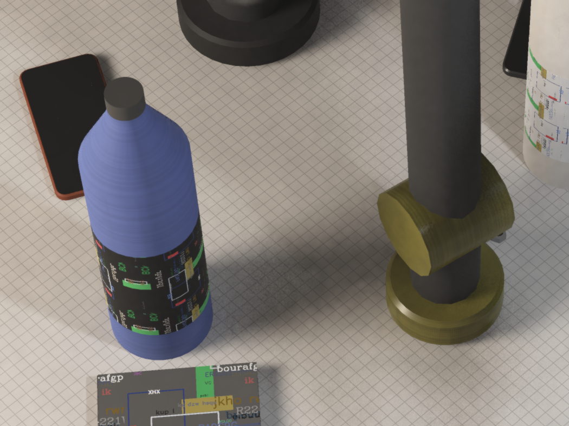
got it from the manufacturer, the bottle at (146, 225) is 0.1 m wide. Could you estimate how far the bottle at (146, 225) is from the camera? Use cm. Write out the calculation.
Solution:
Actual size = 10.0 cm (as stated)
Edge pixels: (90, 226), (198, 210)
Size in pixels = √((198 − 90)² + (226 − 210)²) = 109 px
Focal length ≈ 2310 px
Depth = focal length × actual size / size in pixels = 2310 × 10.0 / 109 = 211.9 cm
